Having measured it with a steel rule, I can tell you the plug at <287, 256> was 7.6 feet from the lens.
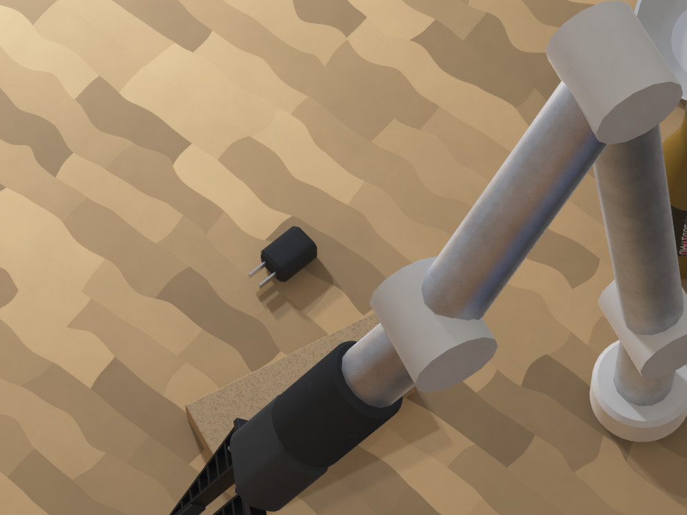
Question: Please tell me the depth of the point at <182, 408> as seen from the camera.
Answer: 7.5 feet.

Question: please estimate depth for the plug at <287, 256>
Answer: 7.6 feet.

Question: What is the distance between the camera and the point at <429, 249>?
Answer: 7.7 feet.

